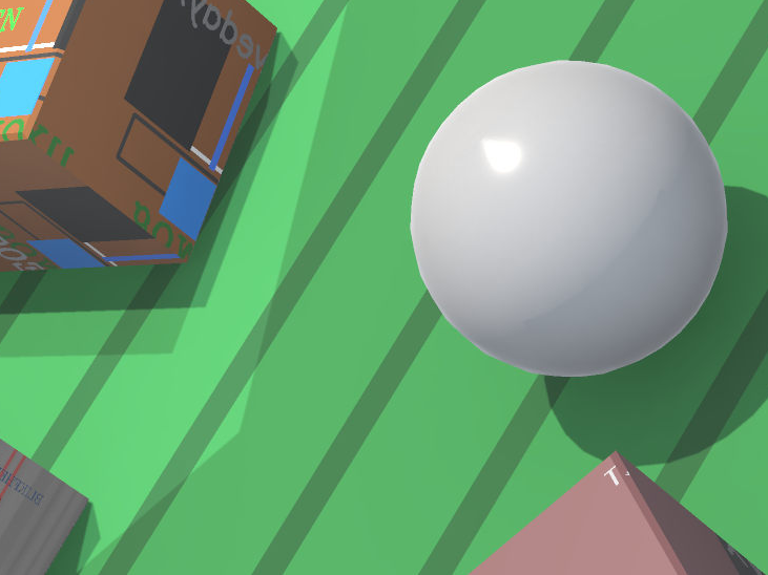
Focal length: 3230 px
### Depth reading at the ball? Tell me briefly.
Close to 41.5 centimetres.

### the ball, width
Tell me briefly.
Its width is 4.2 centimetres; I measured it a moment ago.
4.2 centimetres

